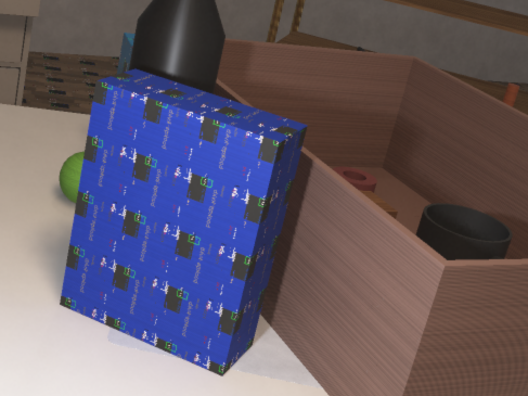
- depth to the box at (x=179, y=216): 795 mm
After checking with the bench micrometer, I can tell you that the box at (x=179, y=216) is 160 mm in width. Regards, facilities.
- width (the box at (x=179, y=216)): 160 mm
